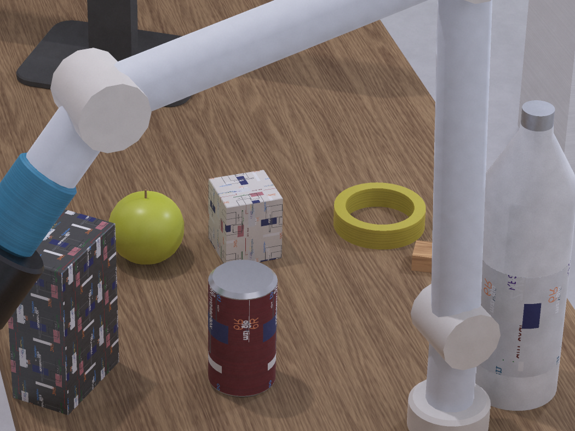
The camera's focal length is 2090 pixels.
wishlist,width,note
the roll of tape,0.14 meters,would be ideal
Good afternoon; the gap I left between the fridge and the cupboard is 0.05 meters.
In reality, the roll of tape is 0.1 meters wide.
